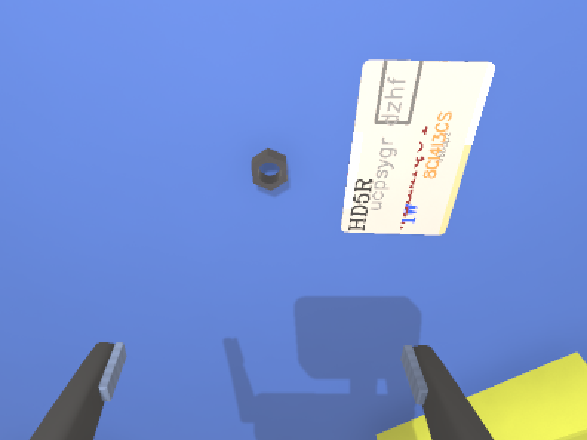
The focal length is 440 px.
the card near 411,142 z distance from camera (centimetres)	20.5
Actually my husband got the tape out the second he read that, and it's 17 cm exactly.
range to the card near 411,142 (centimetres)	17
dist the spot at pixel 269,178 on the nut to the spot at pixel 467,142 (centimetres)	7.6
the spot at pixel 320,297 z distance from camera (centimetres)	21.3
